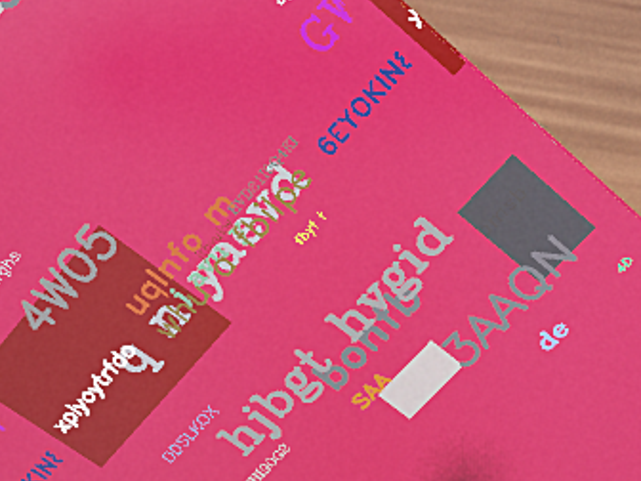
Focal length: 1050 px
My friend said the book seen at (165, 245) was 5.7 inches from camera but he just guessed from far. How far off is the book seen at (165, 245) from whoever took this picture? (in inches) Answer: 7.9 inches, roughly.
